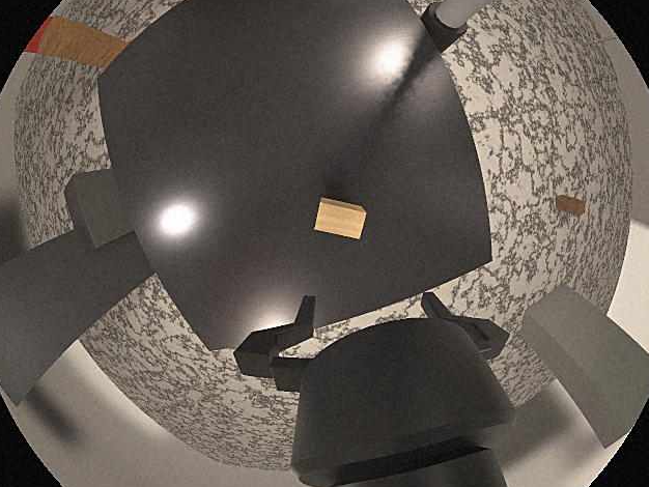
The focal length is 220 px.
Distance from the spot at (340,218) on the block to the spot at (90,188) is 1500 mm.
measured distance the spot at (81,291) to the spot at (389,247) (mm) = 1406
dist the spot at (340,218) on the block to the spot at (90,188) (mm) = 1500
